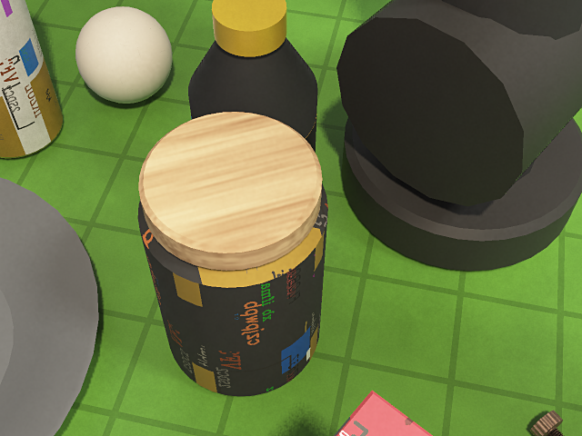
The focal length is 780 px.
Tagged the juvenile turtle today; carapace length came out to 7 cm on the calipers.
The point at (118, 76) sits 45 cm from the camera.
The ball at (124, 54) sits 44 cm from the camera.
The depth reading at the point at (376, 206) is 40 cm.
